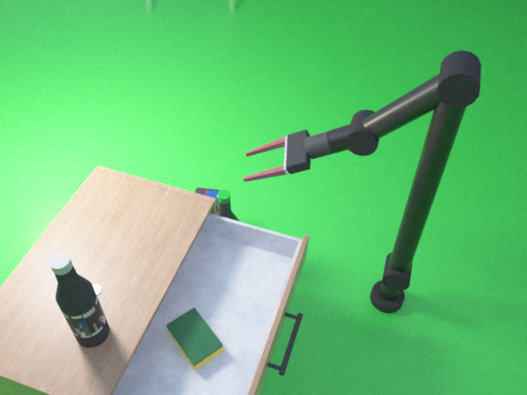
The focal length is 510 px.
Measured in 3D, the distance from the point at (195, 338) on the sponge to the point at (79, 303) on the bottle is 28 cm.
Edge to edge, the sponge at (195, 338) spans 7 cm.
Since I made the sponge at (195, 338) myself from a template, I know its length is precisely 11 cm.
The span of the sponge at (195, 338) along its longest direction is 11 cm.
